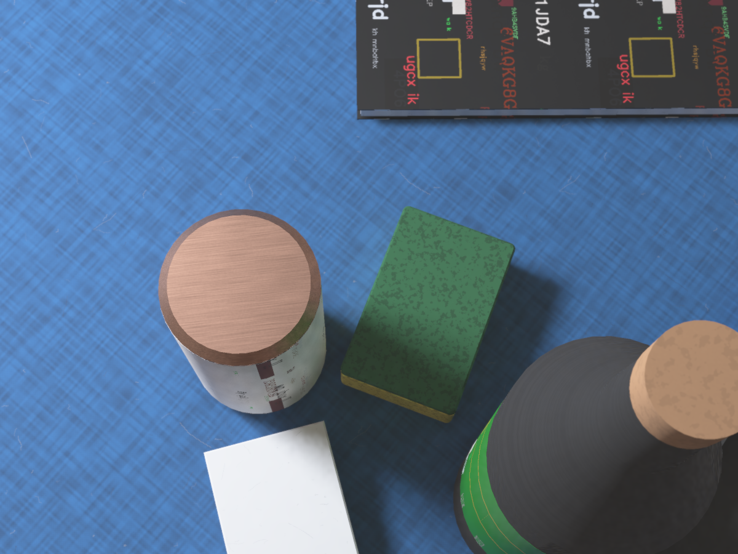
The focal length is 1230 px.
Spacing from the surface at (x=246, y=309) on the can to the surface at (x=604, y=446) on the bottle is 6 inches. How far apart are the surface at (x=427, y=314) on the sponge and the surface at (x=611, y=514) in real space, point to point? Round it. roughly 7 inches
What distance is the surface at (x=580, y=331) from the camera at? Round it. roughly 20 inches
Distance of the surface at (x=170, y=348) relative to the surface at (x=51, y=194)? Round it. roughly 3 inches
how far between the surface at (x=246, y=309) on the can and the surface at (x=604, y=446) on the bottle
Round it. 6 inches
